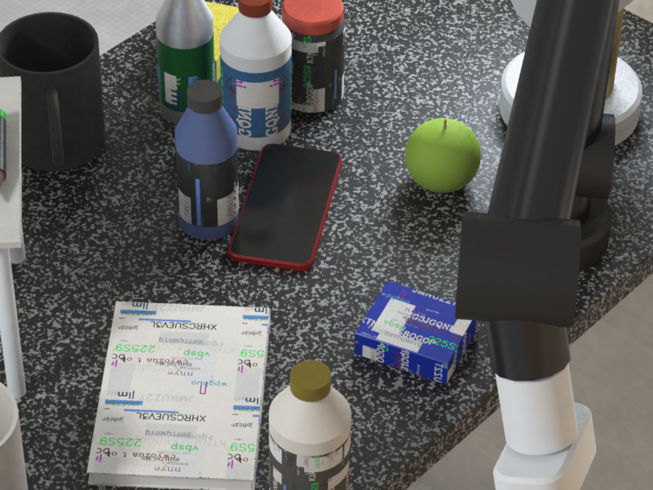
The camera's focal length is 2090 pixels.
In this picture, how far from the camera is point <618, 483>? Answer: 2.5 m
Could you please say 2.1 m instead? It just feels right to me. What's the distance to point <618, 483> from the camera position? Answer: 2.5 m
